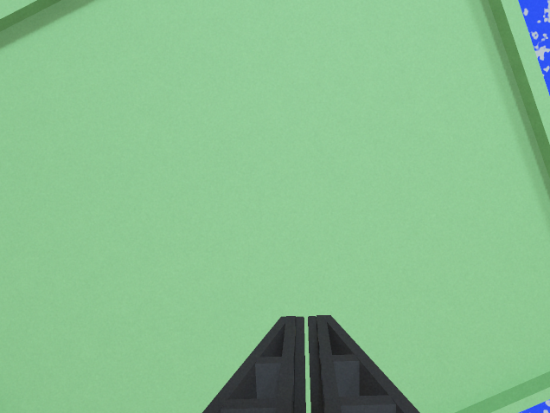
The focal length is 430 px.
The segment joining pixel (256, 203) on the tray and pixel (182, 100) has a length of 54 mm.
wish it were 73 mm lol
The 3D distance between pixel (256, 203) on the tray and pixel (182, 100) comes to 54 mm.
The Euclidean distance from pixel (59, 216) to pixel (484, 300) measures 201 mm.
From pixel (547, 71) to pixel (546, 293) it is 104 mm.
